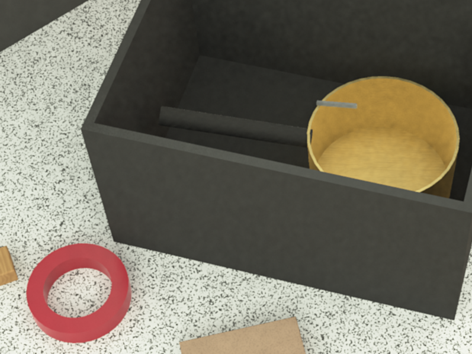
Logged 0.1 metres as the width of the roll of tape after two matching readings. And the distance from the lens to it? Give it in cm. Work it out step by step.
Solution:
Physical size ≈ 10.0 cm (as stated)
Endpoints: (29, 309), (127, 277)
Size in pixels = √((127 − 29)² + (309 − 277)²) = 103 px
Focal length ≈ 1220 px
Depth = focal length × physical size / size in pixels = 1220 × 10.0 / 103 = 118.4 cm
